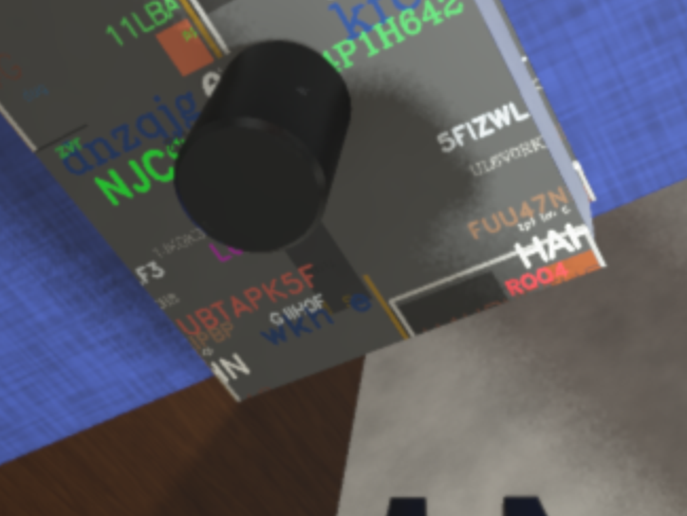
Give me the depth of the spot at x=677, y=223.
726 mm
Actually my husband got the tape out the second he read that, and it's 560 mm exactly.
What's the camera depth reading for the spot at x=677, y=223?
560 mm
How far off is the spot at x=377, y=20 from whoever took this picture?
174 mm
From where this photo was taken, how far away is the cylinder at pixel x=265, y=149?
153 mm
